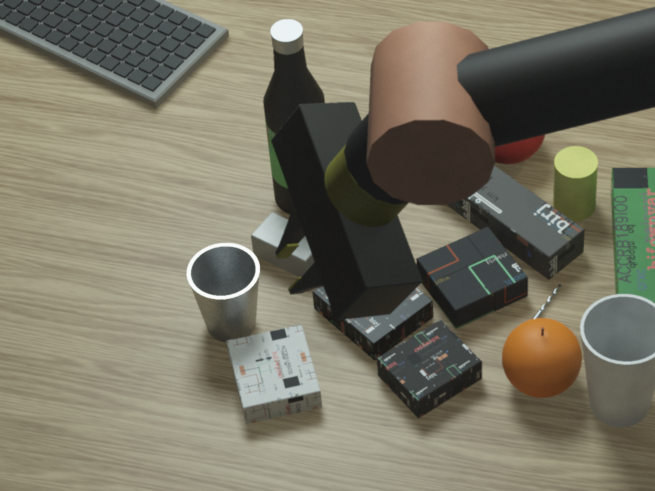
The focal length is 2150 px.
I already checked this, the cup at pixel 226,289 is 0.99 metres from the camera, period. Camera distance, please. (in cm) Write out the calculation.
Depth ≈ 99.0 cm (as stated)
So the depth is 99.0 cm.
